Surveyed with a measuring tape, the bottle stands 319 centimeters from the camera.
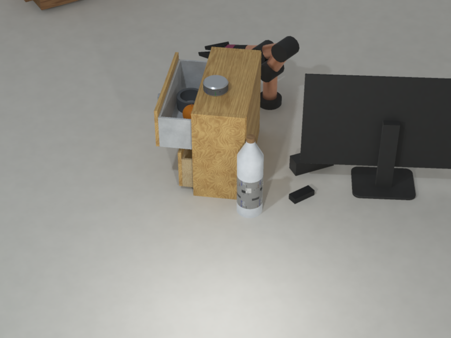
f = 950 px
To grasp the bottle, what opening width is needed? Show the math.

Depth ≈ 319.0 cm (your figure)
Endpoints: (237, 176), (263, 176)
Apparent span = 263 − 237 = 26 px
Physical span = depth × apparent span / focal length = 319.0 × 26 / 950 = 8.7 cm
